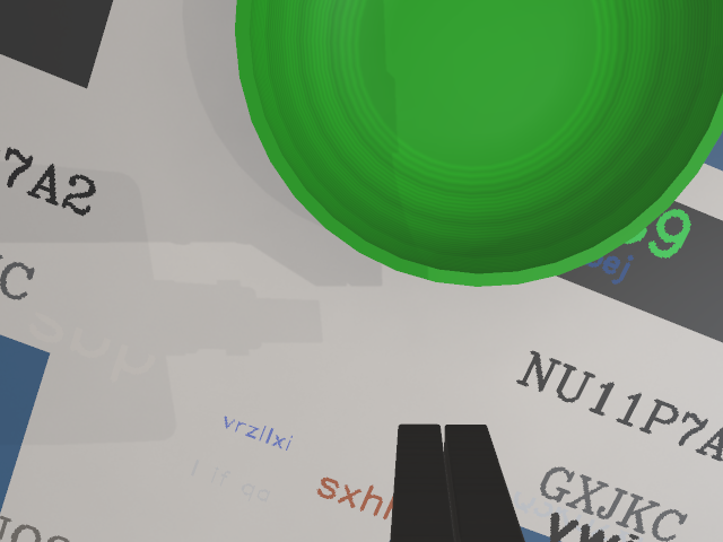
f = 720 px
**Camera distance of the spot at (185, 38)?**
177mm

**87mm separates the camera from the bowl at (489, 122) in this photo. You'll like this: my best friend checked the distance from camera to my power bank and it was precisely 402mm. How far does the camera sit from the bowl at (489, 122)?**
87mm

